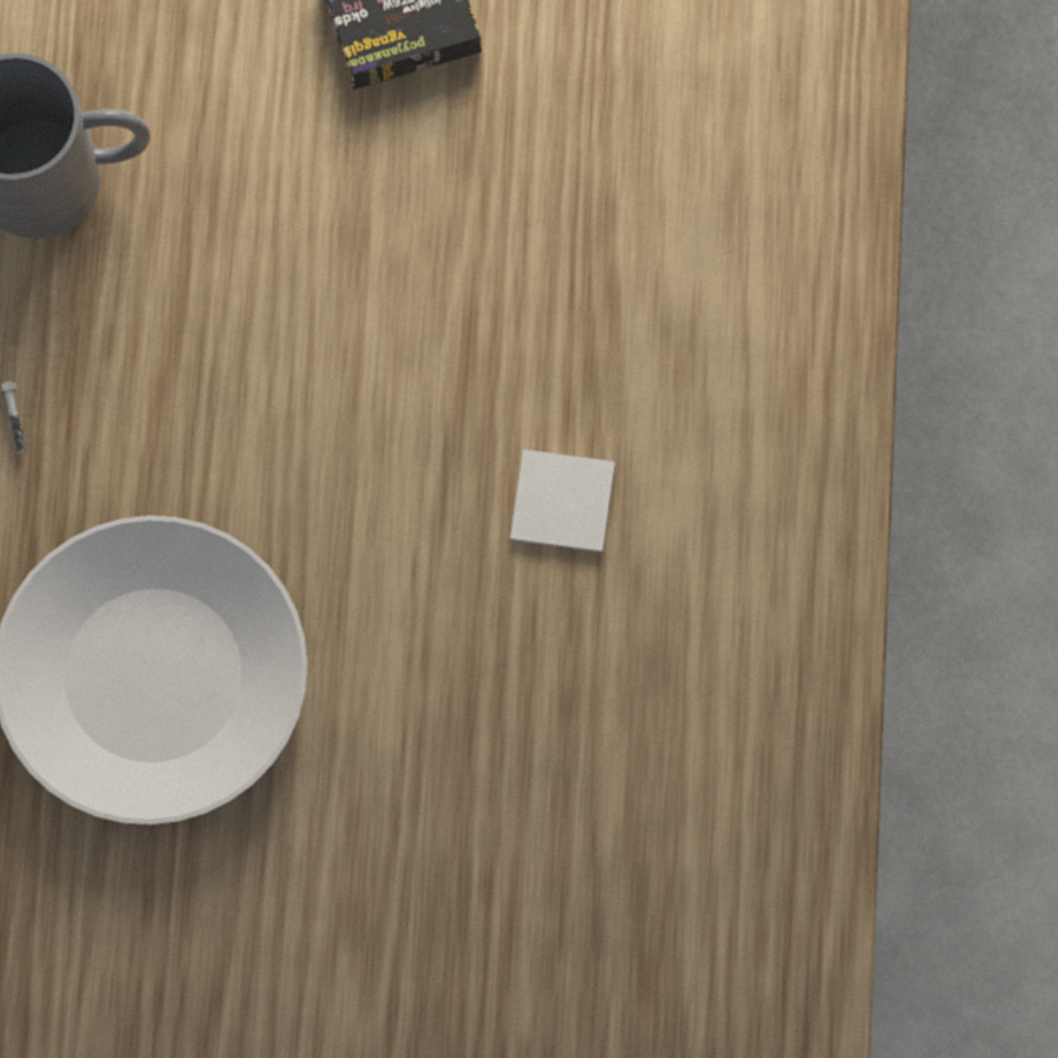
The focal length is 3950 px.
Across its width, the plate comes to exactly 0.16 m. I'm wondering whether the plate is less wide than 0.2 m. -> yes
